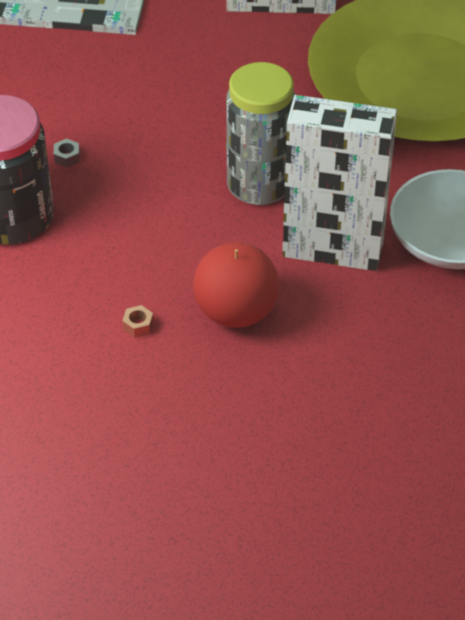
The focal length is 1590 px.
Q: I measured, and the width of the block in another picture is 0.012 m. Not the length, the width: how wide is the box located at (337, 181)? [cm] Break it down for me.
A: Distance from the camera ≈ 147.5 cm
Edges: (285, 177), (388, 188)
Apparent span = √((388 − 285)² + (188 − 177)²) = 104 px
True span = distance from the camera × apparent span ÷ focal length = 147.5 × 104 ÷ 1590 = 9.6 cm
